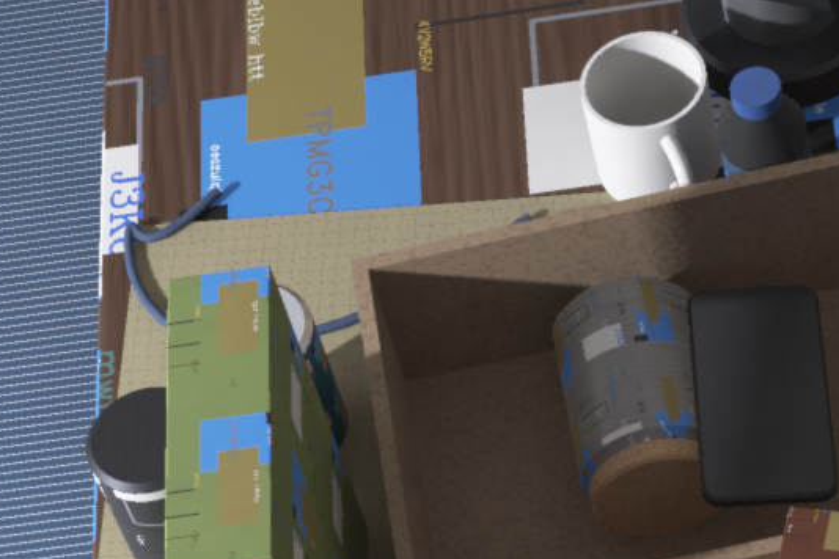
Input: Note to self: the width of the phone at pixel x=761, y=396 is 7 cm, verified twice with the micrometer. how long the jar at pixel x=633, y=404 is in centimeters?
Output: approx. 14 cm
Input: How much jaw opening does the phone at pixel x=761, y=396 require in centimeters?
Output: 7 cm
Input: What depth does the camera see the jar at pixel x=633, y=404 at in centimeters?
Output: approx. 180 cm
